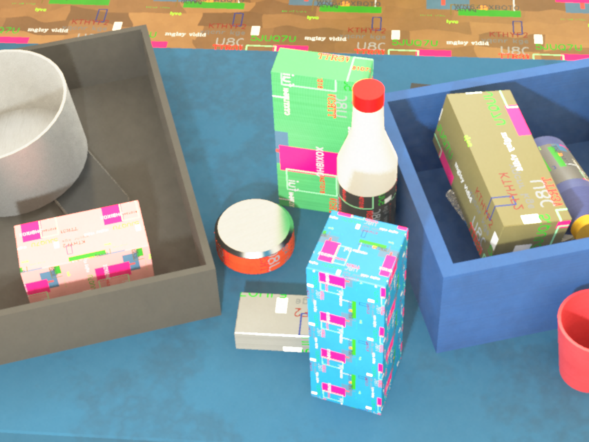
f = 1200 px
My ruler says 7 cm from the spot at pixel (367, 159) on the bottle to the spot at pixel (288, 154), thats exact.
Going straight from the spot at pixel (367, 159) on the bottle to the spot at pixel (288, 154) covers 7 cm.
